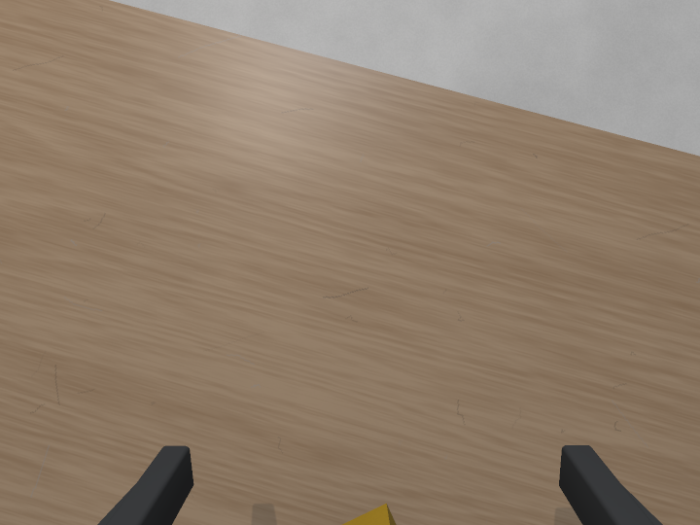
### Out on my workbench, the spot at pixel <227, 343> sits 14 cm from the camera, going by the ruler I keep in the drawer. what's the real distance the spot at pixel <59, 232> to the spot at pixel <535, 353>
approximately 15.8 cm

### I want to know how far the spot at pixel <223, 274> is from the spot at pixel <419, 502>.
approximately 9.4 cm

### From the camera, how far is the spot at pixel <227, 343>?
14 cm

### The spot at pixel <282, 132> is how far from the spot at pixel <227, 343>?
approximately 7.1 cm

